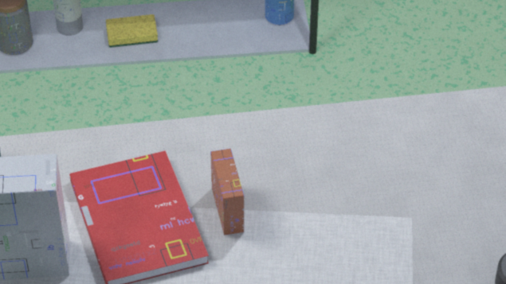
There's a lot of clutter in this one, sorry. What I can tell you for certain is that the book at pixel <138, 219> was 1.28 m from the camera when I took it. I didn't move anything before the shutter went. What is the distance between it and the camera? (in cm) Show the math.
Distance from the camera ≈ 128.0 cm, as given
So the depth is 128.0 cm.
